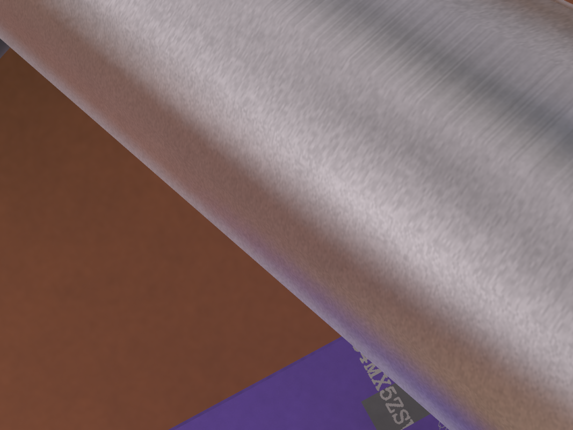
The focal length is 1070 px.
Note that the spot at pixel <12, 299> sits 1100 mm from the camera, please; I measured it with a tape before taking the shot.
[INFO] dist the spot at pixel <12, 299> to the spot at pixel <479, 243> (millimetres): 1020
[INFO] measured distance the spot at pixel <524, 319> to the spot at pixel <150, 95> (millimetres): 80
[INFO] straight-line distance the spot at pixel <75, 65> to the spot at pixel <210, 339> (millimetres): 905
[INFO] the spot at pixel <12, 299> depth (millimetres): 1100
